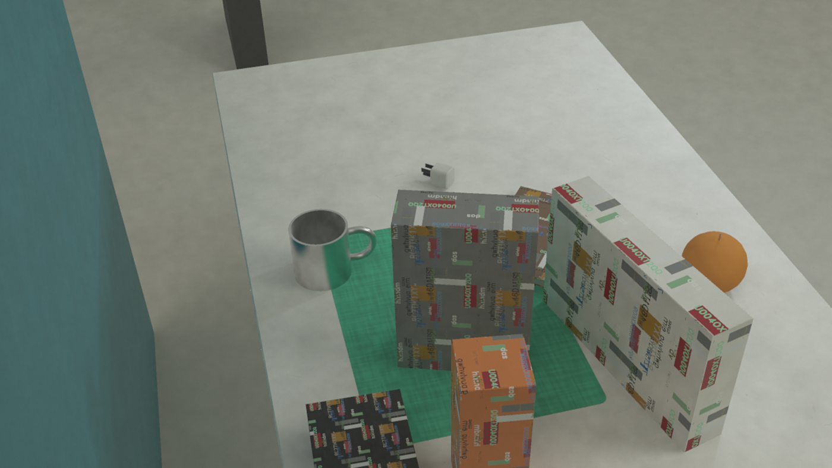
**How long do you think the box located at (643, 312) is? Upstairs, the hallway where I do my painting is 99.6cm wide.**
29.7cm.

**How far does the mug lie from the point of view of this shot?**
122.4cm.

